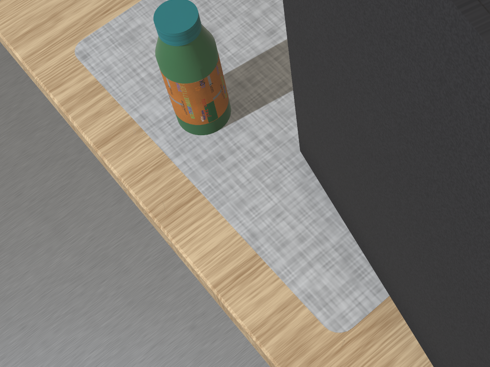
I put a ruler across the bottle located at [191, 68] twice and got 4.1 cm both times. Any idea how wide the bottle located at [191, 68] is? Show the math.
Physical span ≈ 4.1 cm, as given
No estimate is needed, so the answer is 4.1 cm.
